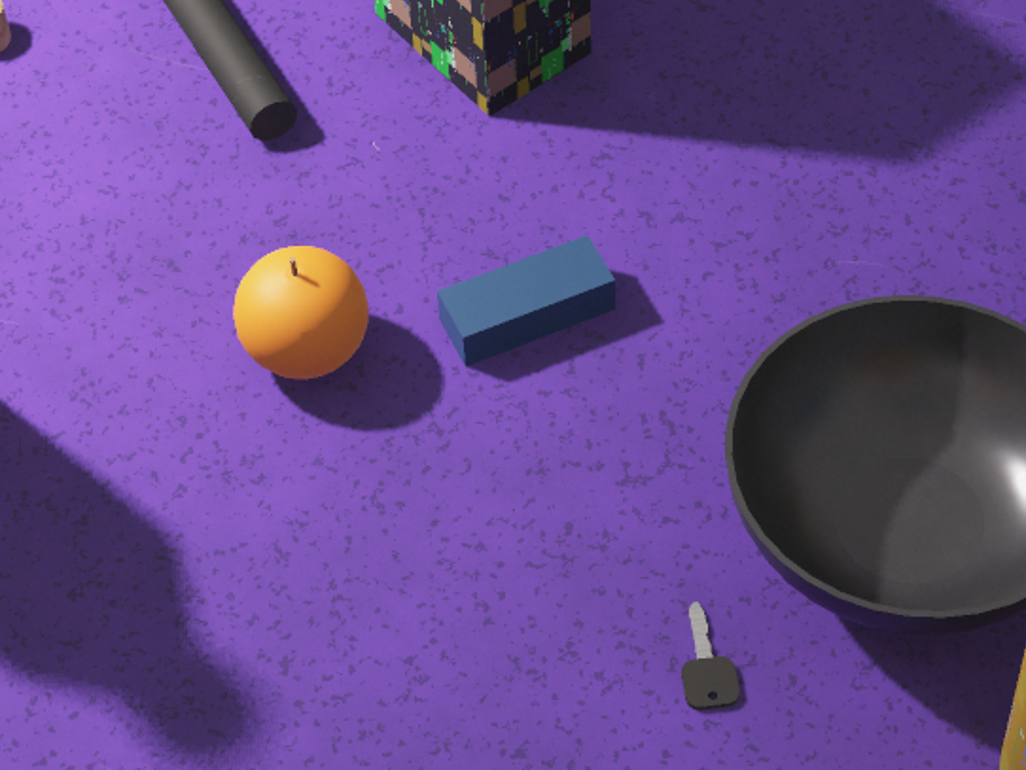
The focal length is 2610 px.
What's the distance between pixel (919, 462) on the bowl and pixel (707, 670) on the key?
~140mm
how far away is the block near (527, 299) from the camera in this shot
~1174mm
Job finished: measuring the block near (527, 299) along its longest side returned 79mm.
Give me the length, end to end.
79mm
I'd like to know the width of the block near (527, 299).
~35mm
